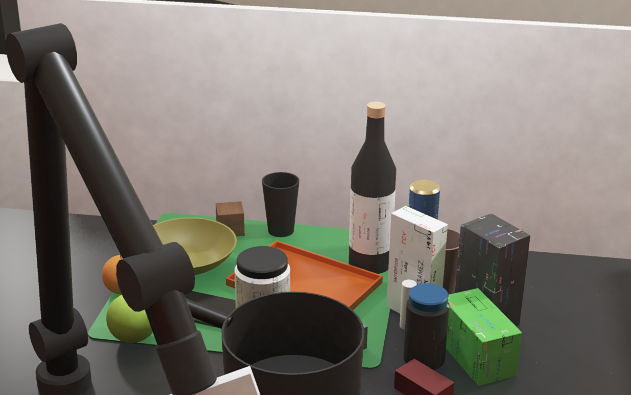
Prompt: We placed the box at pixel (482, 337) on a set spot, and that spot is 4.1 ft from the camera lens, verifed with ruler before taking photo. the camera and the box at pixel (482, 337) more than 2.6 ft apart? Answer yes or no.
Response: yes

